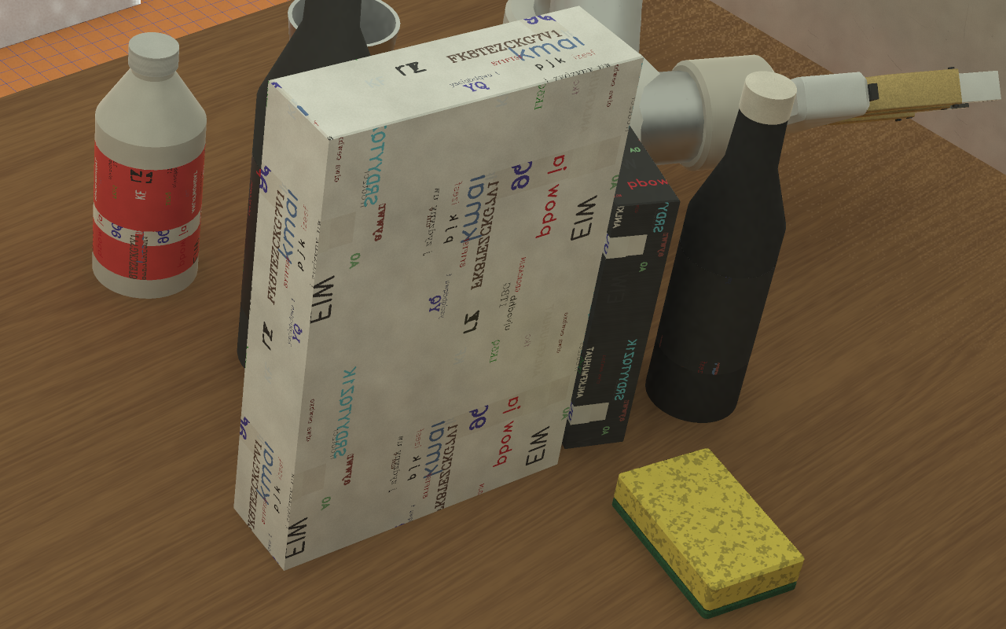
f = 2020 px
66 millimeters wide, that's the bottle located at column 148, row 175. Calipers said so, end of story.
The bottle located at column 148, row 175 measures 66 millimeters across.
